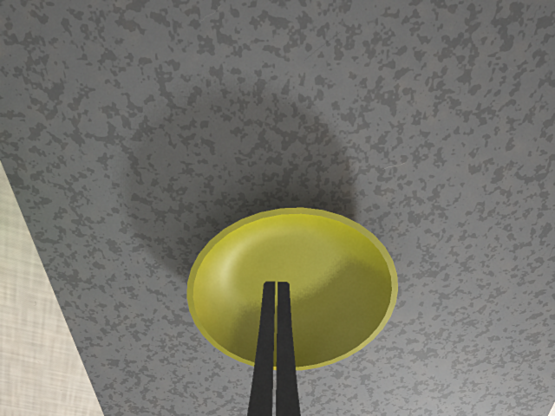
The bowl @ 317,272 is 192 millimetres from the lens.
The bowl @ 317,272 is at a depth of 192 millimetres.
